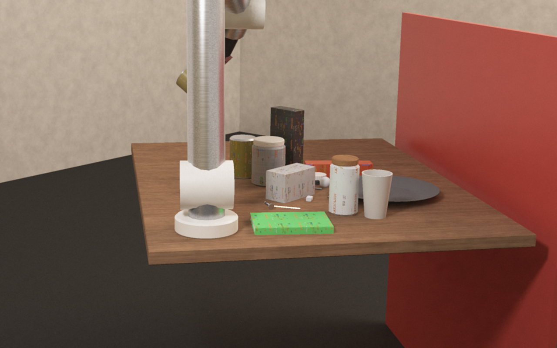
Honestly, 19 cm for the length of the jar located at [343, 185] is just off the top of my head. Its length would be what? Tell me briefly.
The overall length of the jar located at [343, 185] works out to 14 cm.

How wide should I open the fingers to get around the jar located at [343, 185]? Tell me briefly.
The span of the jar located at [343, 185] from edge to edge is 7 cm.

